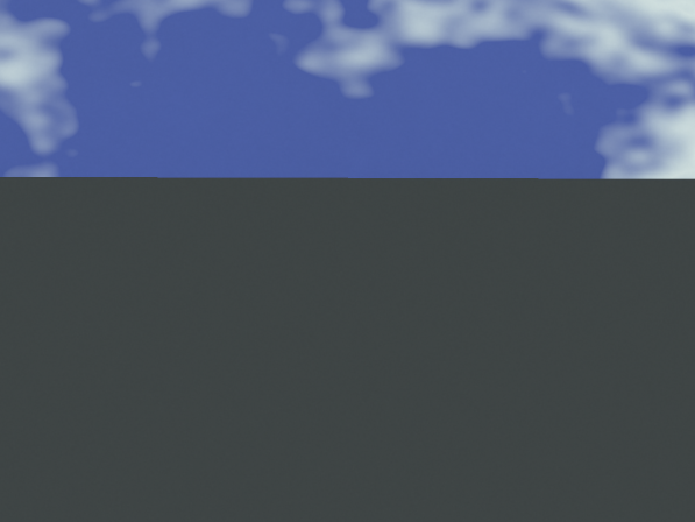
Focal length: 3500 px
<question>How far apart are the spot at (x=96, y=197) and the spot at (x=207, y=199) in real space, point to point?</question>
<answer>Around 1.4cm.</answer>
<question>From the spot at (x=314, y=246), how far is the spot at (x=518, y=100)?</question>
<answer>Roughly 4.5cm.</answer>
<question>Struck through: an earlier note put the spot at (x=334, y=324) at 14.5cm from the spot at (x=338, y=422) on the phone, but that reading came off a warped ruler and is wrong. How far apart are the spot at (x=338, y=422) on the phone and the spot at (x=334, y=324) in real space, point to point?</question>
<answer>Just about 1.5cm.</answer>
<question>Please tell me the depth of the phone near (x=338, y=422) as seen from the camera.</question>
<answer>Somewhere near 40.2cm.</answer>
